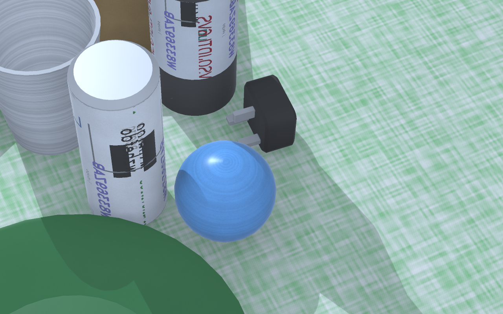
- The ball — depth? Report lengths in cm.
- 65.1 cm.
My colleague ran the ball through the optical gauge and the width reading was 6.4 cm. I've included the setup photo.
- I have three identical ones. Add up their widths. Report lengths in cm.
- 19.2 cm.
